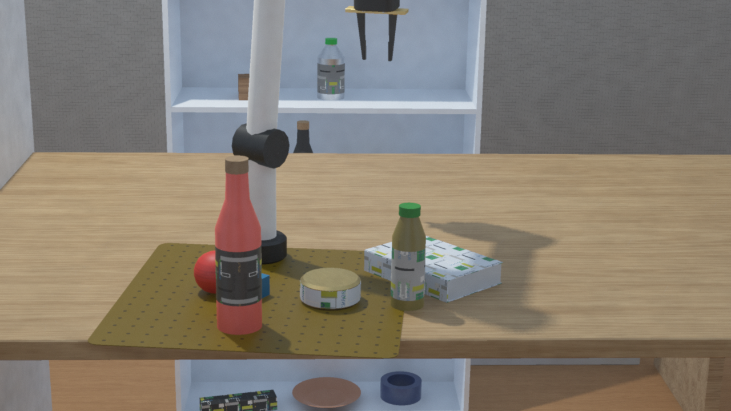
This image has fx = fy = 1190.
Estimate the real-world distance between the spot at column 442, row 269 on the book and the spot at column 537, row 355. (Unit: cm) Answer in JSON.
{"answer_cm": 21}

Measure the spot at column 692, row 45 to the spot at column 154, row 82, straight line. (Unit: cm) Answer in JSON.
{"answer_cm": 211}

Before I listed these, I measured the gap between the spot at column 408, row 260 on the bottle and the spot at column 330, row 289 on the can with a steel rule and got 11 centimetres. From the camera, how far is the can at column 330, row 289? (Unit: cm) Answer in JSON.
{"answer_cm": 157}

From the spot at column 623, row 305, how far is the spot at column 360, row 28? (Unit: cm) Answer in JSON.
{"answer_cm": 62}

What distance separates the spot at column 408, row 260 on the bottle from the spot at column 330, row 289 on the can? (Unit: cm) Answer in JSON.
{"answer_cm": 11}

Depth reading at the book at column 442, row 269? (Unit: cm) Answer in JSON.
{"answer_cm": 165}

